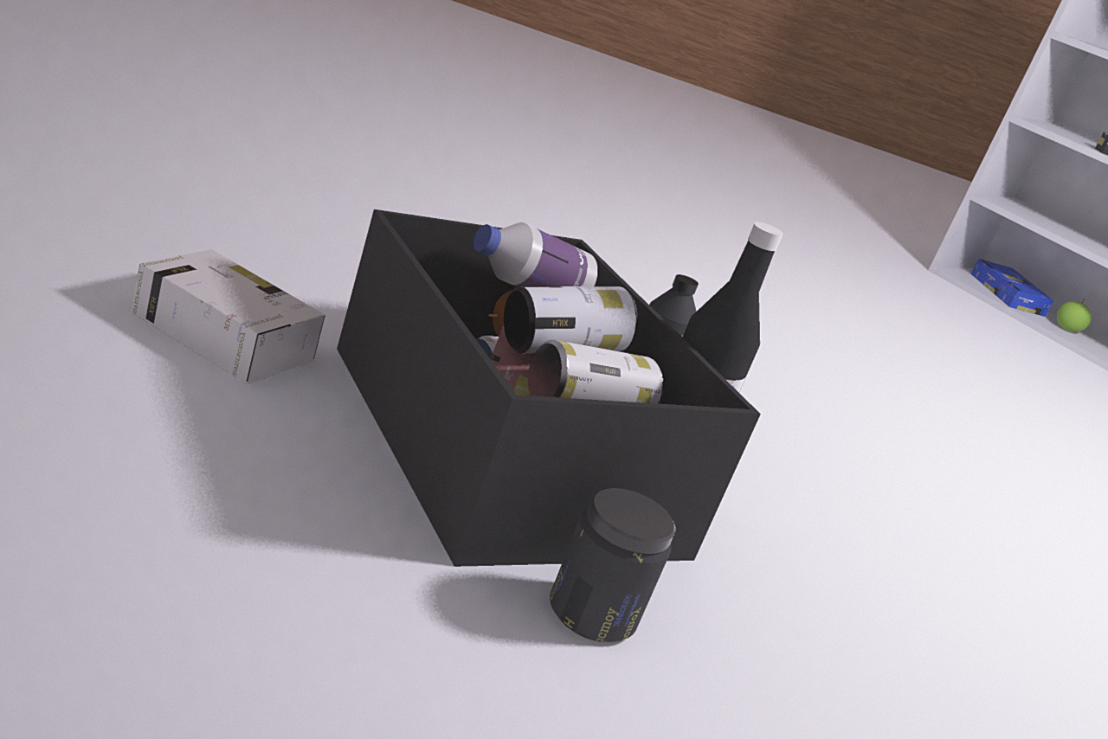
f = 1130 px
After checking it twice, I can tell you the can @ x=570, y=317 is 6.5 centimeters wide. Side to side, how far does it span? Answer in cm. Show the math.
Physical size = 6.5 cm (given)
Answer: 6.5 cm
